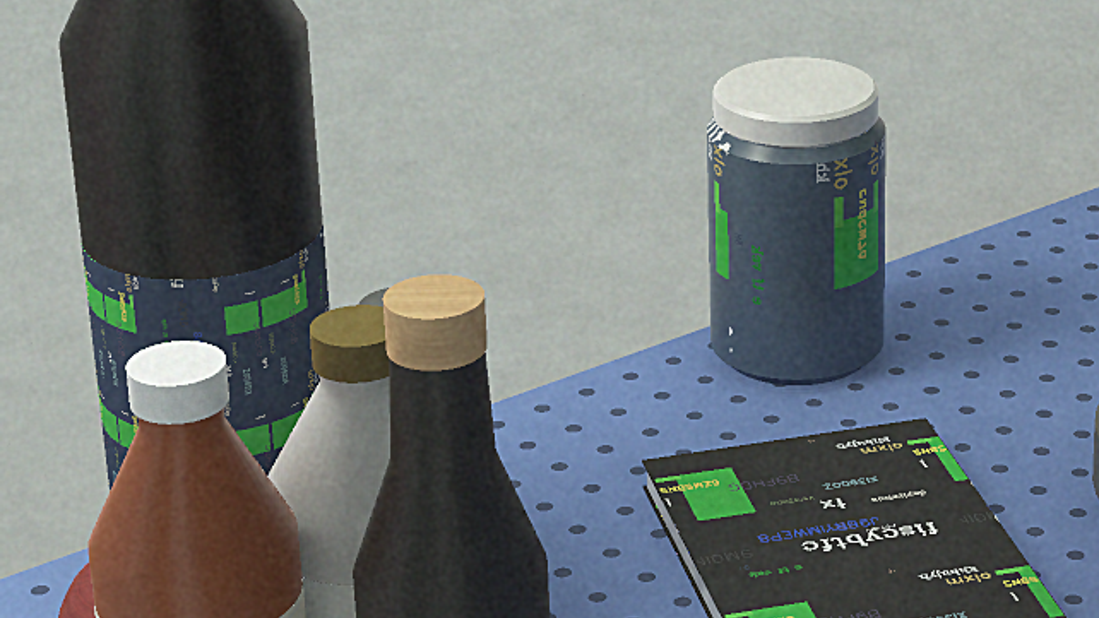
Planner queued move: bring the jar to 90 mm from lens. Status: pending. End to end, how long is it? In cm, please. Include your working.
Distance from the camera ≈ 133.5 cm
Endpoints: (796, 57), (796, 384)
Apparent size = 384 − 57 = 327 px
Focal length ≈ 3030 px
Real size = distance from the camera × apparent size ÷ focal length = 133.5 × 327 ÷ 3030 = 14.4 cm
